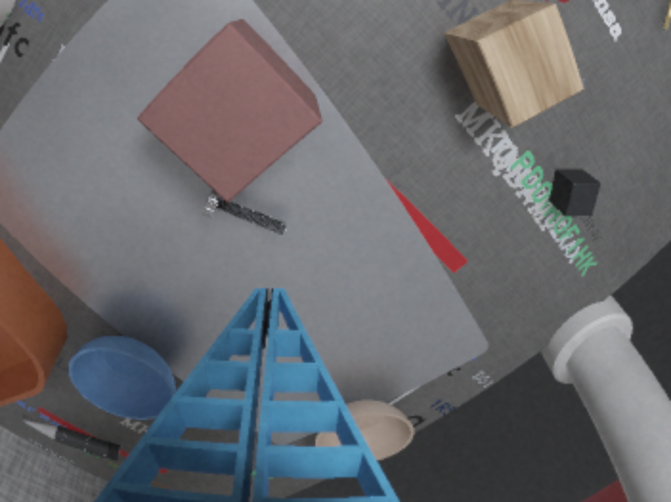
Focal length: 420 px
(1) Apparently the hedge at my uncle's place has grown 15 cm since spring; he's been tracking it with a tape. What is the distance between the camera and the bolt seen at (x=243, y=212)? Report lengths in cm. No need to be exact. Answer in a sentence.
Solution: It's about 23 cm away.
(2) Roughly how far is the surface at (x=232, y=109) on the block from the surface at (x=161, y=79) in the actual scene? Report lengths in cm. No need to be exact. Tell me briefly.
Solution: Estimated: 7 cm.
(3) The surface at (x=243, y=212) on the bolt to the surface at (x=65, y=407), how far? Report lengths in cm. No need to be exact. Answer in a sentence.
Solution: That's roughly 30 cm.
